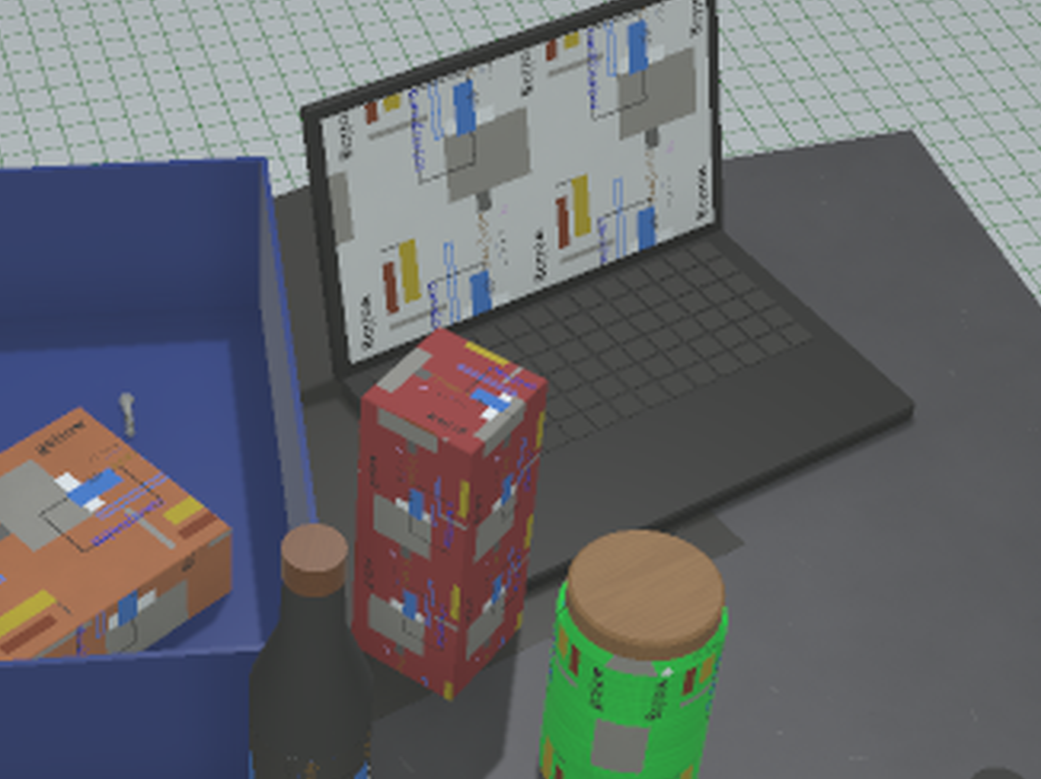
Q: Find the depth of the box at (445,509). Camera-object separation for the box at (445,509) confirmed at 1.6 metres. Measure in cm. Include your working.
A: Distance = 160.0 cm (from the question)
So the depth is 160.0 cm.
